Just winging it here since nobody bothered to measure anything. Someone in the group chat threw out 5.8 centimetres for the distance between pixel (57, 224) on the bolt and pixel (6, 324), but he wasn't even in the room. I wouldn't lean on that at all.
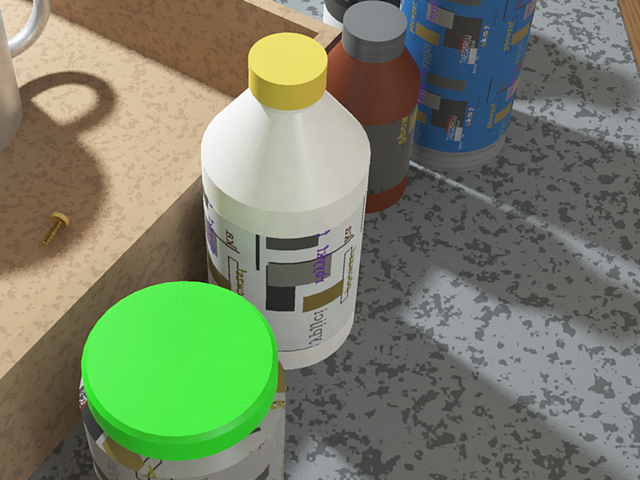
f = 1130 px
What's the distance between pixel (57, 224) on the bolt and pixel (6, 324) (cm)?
6
